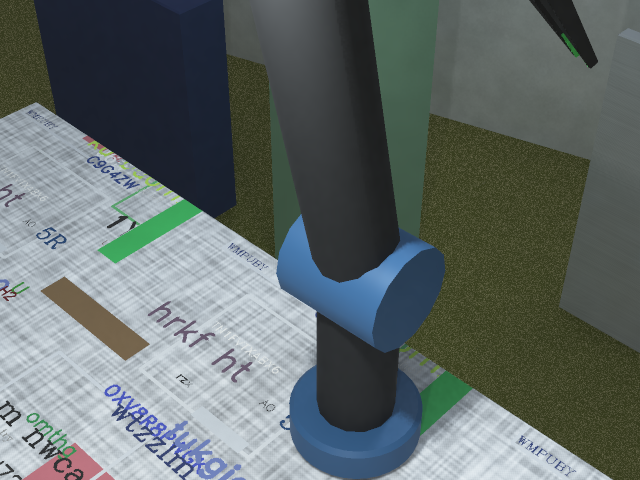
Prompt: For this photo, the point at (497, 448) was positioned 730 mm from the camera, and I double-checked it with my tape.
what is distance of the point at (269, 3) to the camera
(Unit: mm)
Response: 457

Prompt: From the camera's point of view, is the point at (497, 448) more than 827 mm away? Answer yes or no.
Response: no

